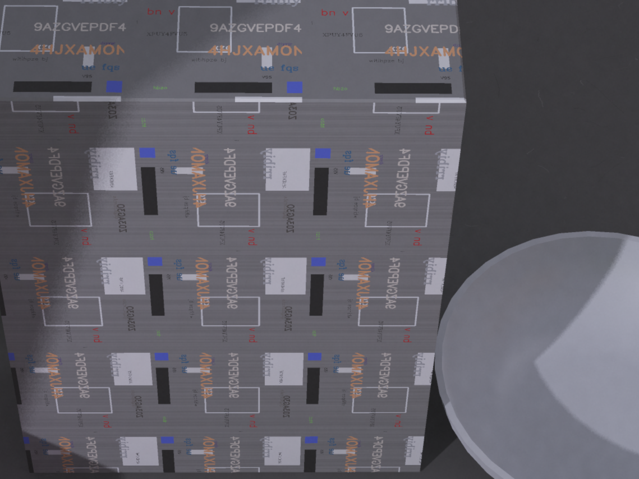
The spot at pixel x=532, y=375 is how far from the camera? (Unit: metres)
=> 0.805m
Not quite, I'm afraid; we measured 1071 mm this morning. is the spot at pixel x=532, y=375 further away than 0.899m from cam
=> yes
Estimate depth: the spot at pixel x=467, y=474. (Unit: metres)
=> 1.034m
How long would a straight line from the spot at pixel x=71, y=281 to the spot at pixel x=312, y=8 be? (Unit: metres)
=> 0.18m
